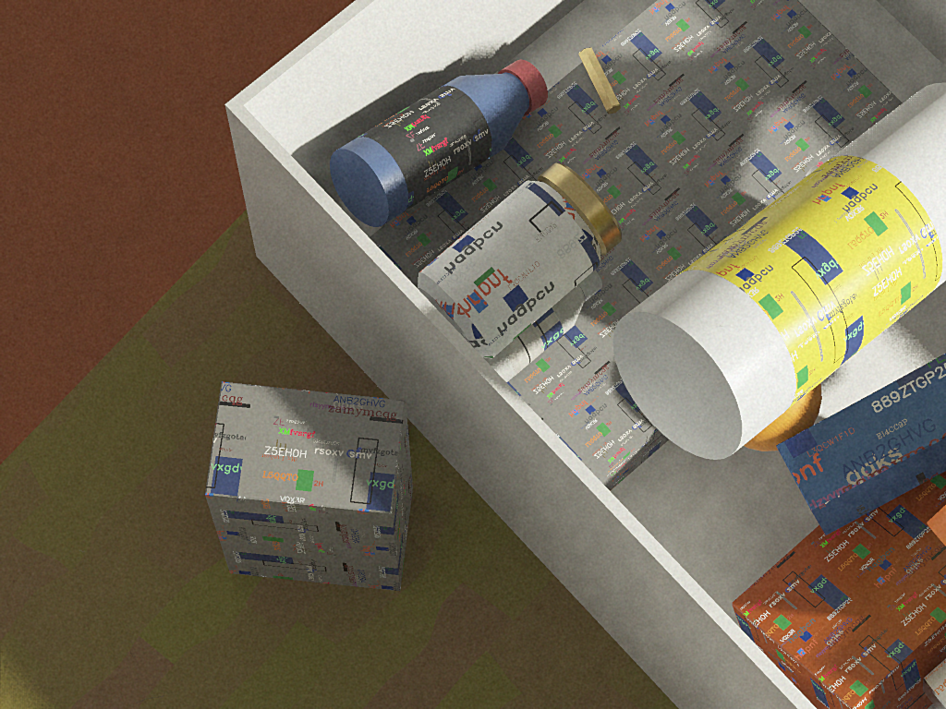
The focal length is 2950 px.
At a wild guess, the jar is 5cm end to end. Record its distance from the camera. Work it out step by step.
True size ≈ 10.6 cm
Endpoints: (449, 321), (596, 194)
Size in the image = √((596 - 449)² + (321 - 194)²) = 194 px
Distance from the camera = focal length × true size / size in the image = 2950 × 10.6 / 194 = 161.2 cm
